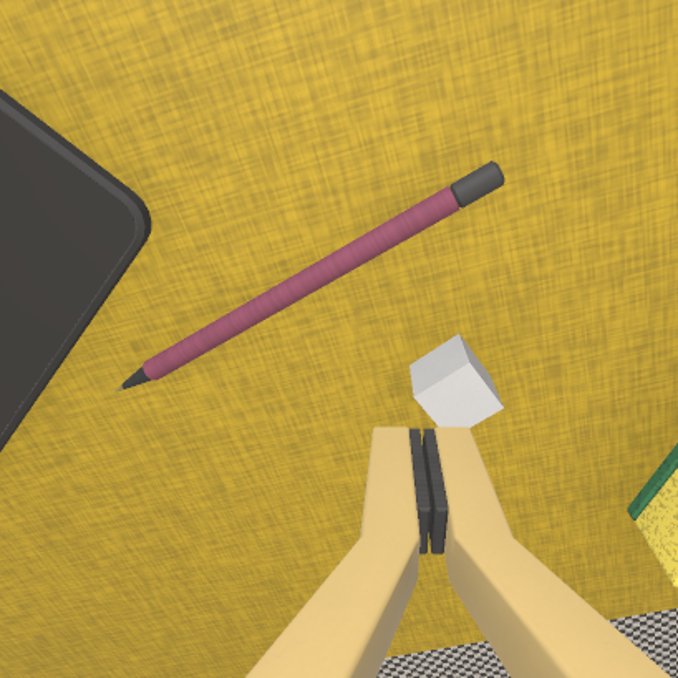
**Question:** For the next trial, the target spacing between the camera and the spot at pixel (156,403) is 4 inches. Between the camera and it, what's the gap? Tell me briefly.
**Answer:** 7.2 inches or so.

